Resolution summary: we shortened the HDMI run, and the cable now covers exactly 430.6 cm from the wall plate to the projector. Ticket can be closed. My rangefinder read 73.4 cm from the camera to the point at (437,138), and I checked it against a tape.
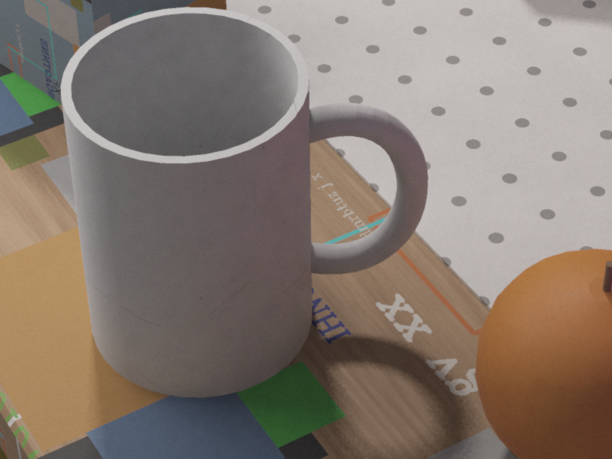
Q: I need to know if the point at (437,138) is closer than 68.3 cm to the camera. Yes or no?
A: No.
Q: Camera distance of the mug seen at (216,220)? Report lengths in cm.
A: 58.1
